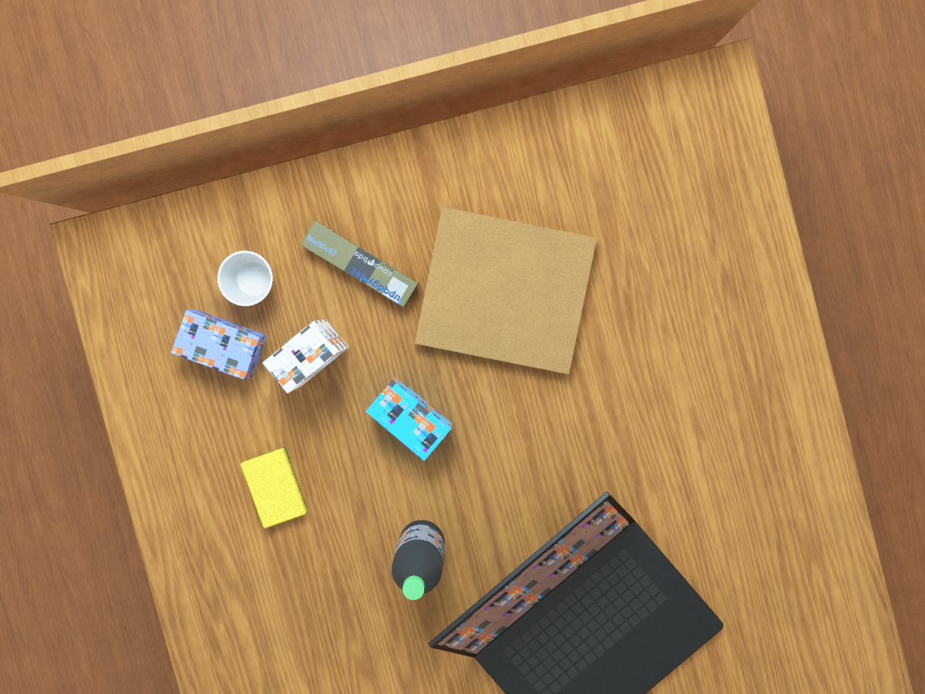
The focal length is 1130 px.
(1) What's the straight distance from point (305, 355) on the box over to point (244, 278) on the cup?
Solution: 23 cm.
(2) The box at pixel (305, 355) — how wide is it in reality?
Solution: 6 cm.
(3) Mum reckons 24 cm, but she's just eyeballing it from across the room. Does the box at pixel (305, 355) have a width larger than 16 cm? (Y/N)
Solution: N.
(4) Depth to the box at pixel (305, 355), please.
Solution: 171 cm.
